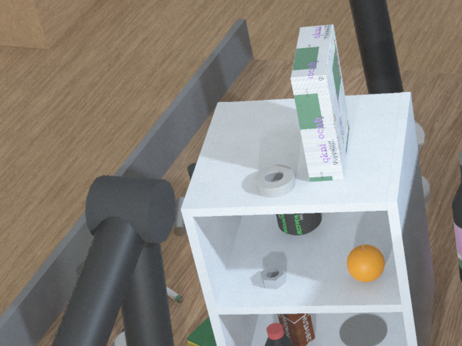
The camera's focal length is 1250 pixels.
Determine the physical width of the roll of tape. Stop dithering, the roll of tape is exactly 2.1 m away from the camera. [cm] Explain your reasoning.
Depth ≈ 210.0 cm (given)
Opposite edges: (256, 185), (294, 176)
Span in the image = √((294 − 256)² + (185 − 176)²) = 39 px
Actual span = depth × span in the image ÷ focal length = 210.0 × 39 ÷ 1250 = 6.6 cm
